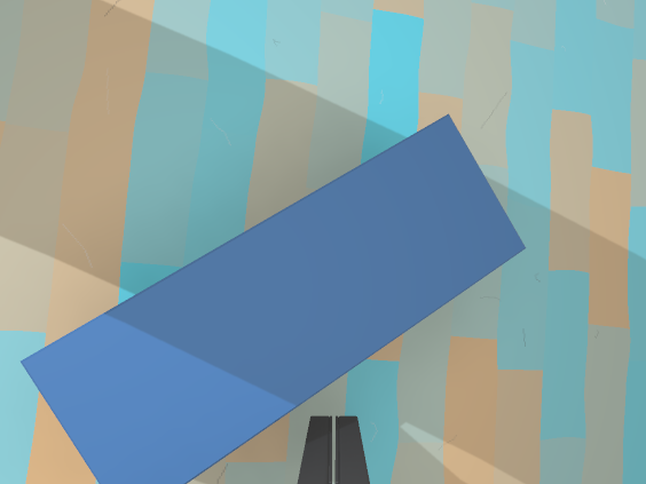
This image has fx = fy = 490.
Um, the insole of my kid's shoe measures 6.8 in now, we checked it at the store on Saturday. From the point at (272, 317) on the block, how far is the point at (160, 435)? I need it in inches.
1.4

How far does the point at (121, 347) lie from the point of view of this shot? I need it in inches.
4.4

